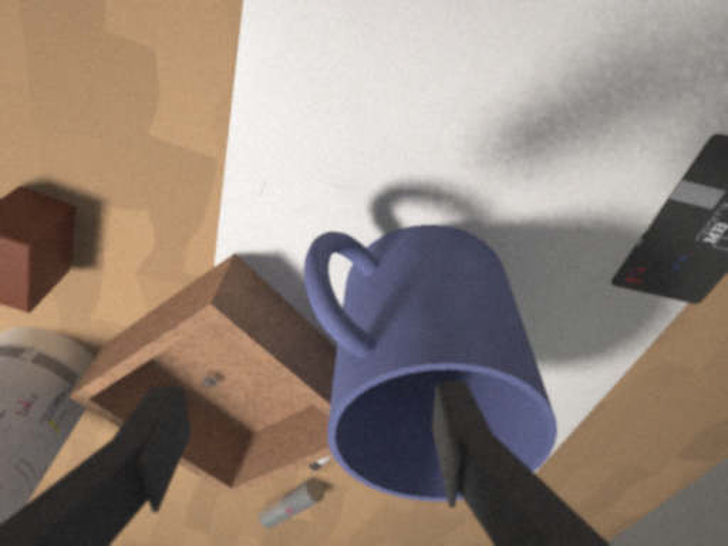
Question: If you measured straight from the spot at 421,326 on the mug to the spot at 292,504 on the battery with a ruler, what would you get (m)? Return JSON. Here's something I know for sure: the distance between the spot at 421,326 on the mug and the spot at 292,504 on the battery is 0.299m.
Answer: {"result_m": 0.299}

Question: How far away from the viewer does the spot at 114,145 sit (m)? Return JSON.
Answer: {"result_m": 0.247}

